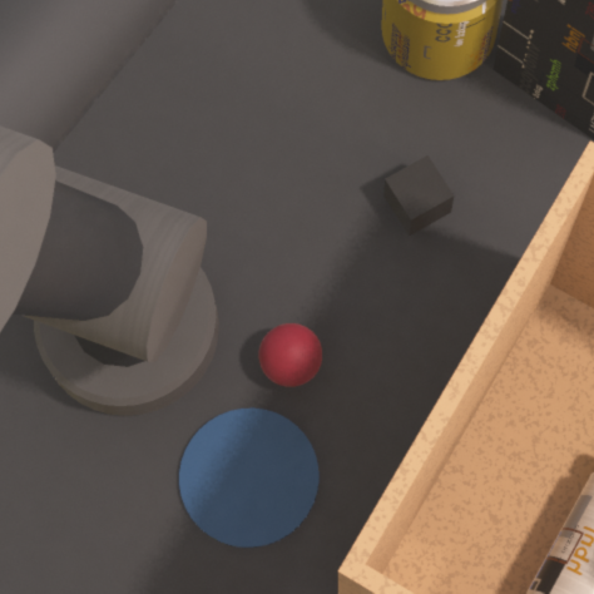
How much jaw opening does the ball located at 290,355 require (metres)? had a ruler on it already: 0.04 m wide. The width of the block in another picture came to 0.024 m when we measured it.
According to the information above, 0.04 m.

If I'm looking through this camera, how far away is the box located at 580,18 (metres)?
1.04 m from the camera.

